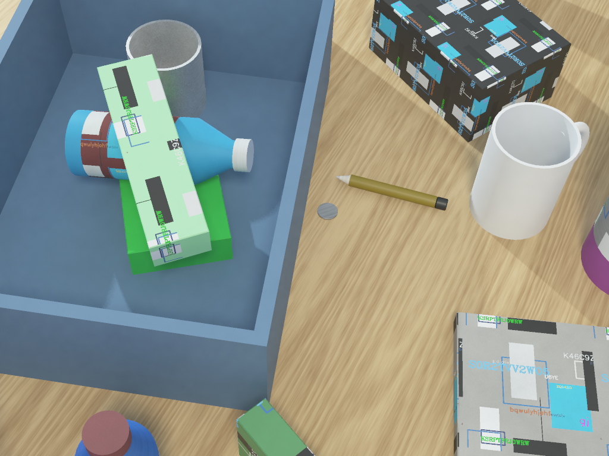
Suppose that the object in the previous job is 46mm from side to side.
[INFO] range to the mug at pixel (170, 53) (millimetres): 901
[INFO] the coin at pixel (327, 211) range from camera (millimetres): 832
